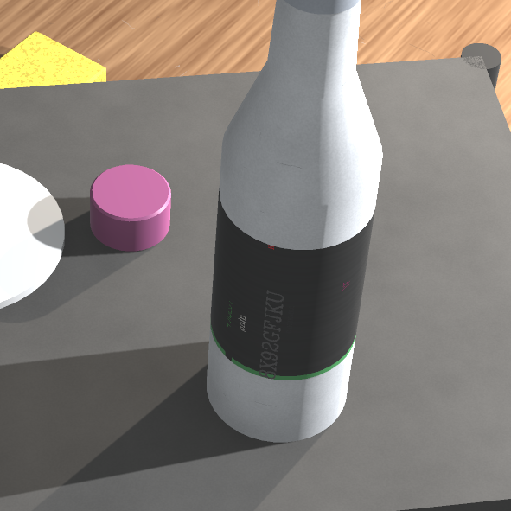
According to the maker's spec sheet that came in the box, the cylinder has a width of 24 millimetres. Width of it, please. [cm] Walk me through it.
True span ≈ 2.4 cm (your figure)
There's nothing to calculate: the width is 2.4 cm.
